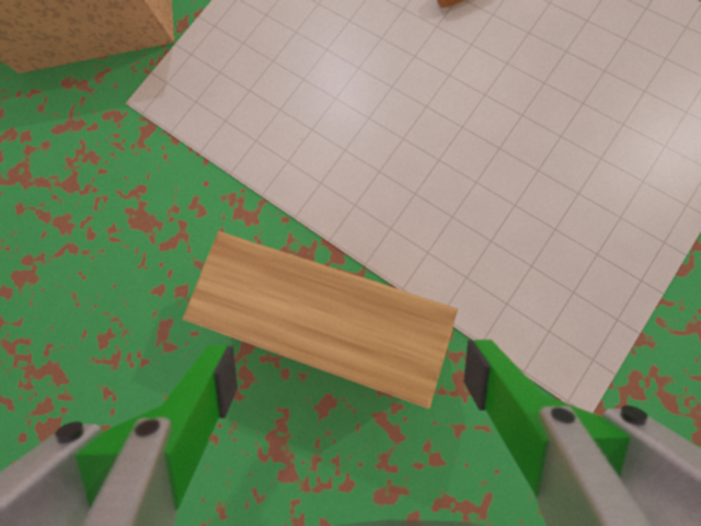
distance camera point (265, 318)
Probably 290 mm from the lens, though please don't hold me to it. 156 mm
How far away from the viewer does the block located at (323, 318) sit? 154 mm
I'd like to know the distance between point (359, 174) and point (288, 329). 109 mm
